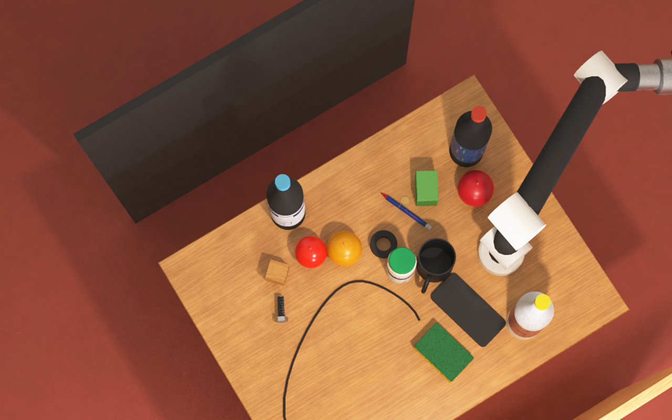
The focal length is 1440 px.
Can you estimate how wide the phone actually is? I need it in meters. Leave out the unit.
0.08
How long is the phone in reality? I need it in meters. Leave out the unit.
0.16
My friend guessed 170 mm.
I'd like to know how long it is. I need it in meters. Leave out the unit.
0.16
